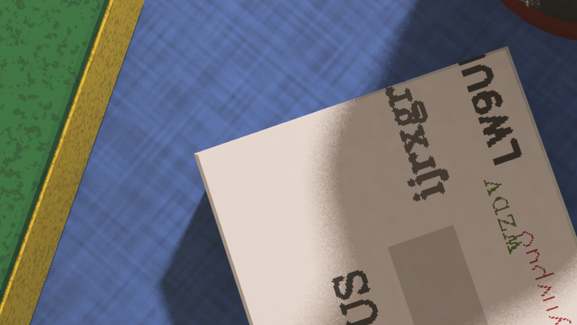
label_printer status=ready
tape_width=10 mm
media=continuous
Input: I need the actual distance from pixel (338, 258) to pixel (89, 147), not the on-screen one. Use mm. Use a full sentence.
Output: The Euclidean distance from pixel (338, 258) to pixel (89, 147) measures 70 mm.
